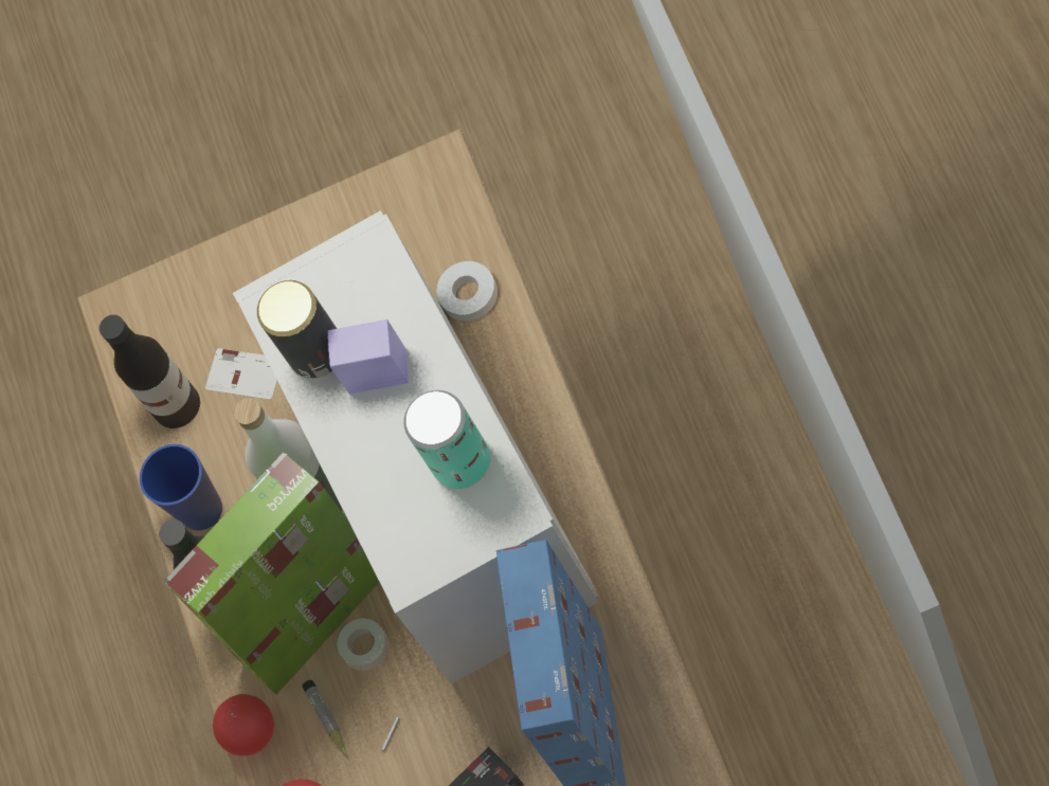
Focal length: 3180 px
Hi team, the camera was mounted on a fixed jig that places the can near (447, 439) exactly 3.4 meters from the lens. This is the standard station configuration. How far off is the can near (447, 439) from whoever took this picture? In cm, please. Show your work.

Depth ≈ 340.0 cm (your figure)
Answer: 340.0 cm
